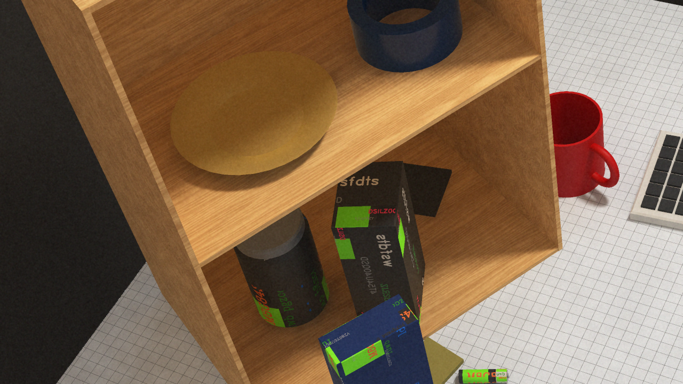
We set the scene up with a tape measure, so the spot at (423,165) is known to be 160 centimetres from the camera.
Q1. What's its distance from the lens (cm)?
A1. 160 centimetres

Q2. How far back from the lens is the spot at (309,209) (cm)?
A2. 158.6 centimetres

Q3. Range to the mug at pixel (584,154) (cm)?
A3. 148.2 centimetres

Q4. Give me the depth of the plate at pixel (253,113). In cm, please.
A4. 126.7 centimetres

